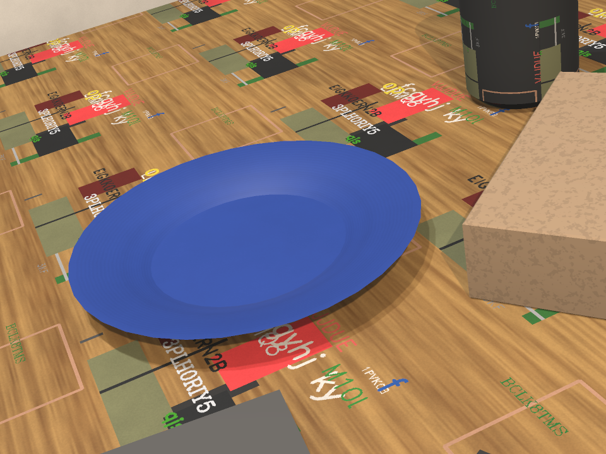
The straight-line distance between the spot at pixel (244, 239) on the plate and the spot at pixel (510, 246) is 14.3cm.
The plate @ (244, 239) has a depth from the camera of 44.4cm.
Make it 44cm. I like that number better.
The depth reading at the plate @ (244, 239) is 44.4cm.
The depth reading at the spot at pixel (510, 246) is 35.4cm.
